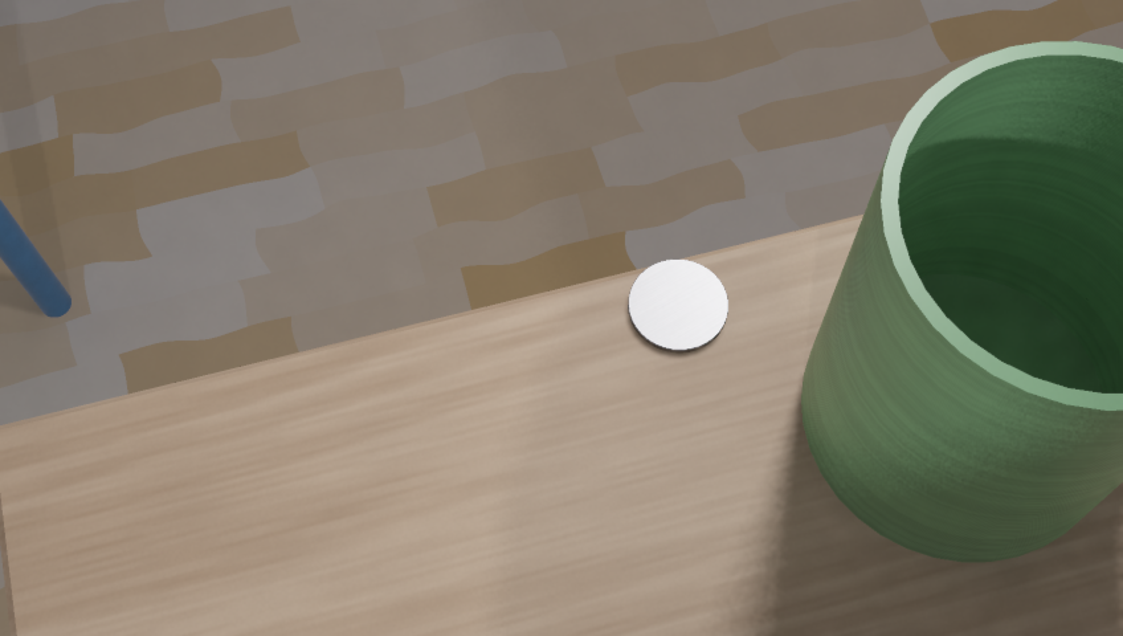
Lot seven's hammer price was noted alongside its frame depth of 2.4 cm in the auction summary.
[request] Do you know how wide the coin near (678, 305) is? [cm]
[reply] 2.4 cm.
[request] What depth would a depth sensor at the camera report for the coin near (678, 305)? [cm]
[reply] 35.6 cm.
